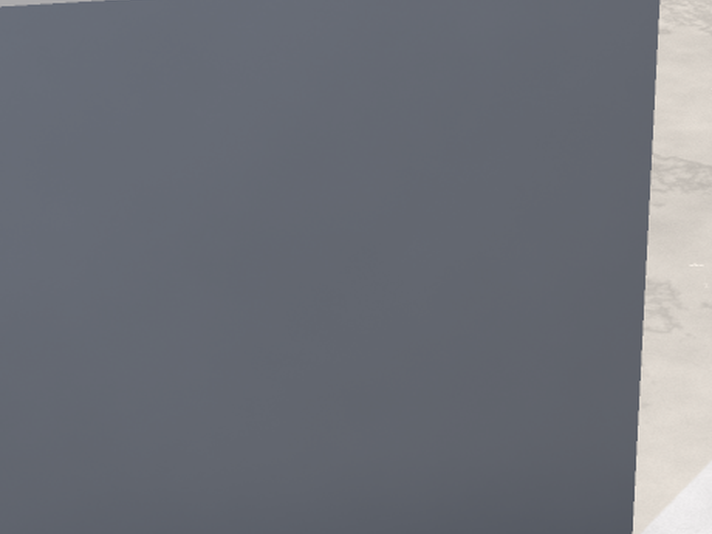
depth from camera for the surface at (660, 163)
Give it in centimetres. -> 76 centimeters
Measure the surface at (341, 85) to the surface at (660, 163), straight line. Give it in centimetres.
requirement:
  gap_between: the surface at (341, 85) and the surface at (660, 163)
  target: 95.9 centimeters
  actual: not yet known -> 33.4 centimeters
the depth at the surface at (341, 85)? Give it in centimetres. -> 45.2 centimeters
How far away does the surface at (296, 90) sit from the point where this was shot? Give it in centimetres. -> 45.2 centimeters
